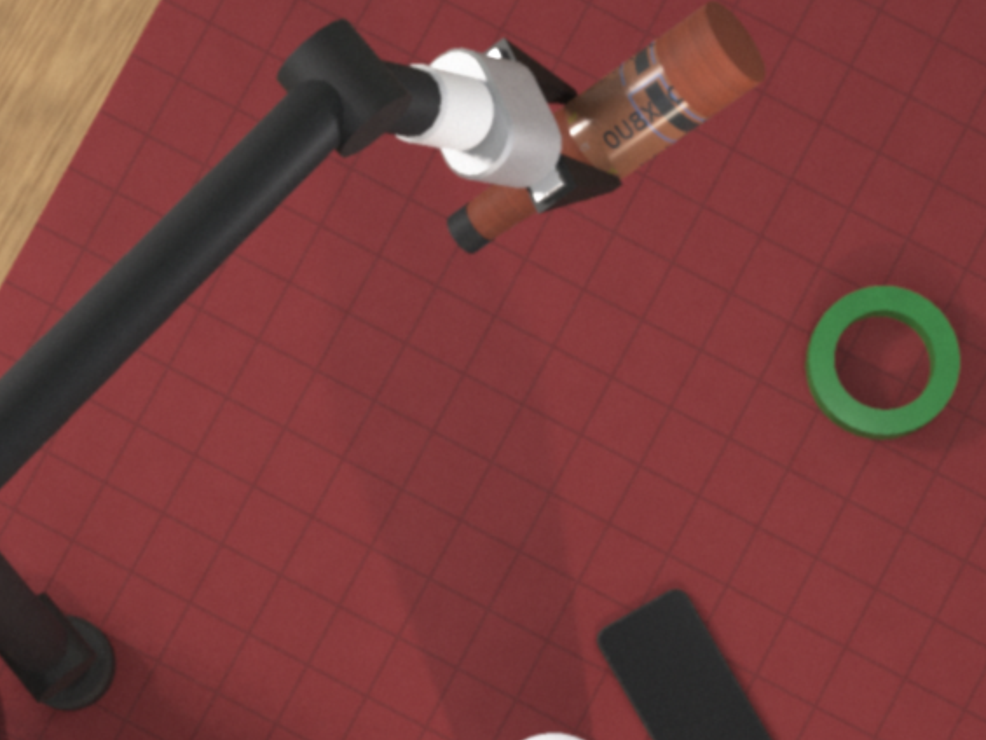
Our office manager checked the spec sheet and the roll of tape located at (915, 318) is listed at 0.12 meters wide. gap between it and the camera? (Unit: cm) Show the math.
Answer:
Real size: about 12.0 cm, as given
Edge pixels: (828, 416), (937, 308)
Apparent size = sqrt((937 - 828)^2 + (416 - 308)^2) = 153 px
Focal length: about 2910 px
Distance from the camera = focal length * real size / apparent size = 2910 * 12.0 / 153 = 228.2 cm
